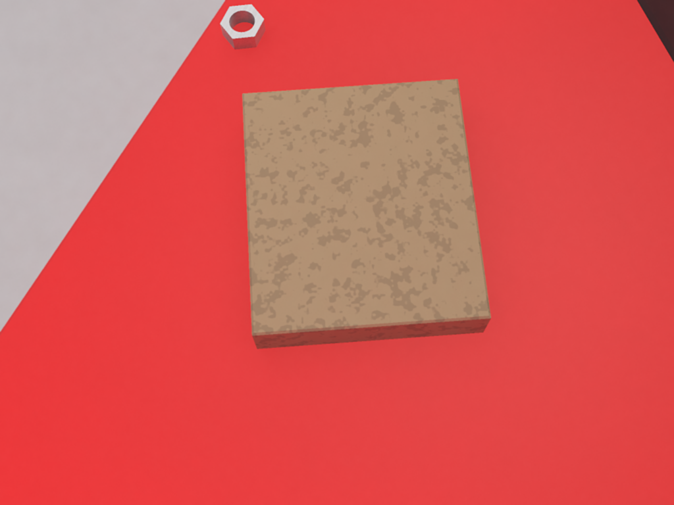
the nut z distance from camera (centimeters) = 38
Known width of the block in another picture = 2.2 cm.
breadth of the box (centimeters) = 8.5
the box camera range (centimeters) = 32.9
